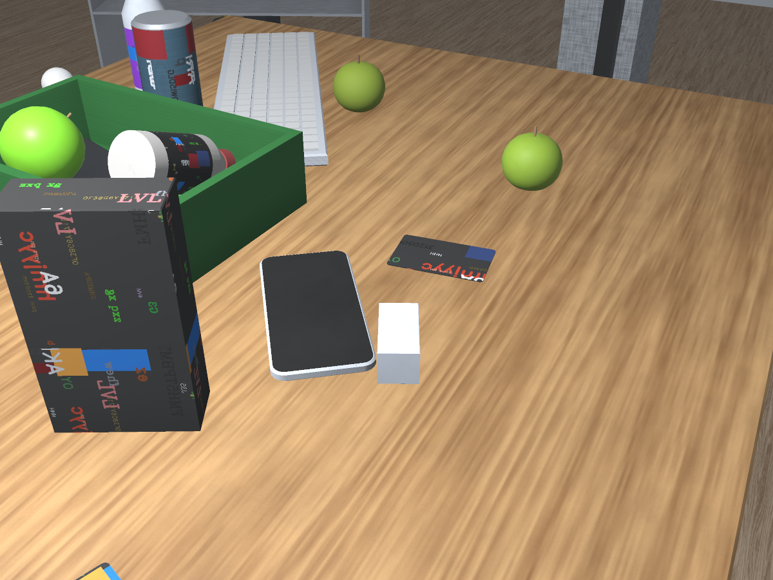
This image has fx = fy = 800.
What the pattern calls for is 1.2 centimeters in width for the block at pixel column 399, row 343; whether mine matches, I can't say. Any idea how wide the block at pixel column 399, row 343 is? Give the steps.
Depth ≈ 56.4 cm
Edge pixels: (377, 343), (419, 343)
Span in pixels = 419 - 377 = 42 px
True span = depth · span in pixels / focal length = 56.4 · 42 / 800 = 3.0 cm
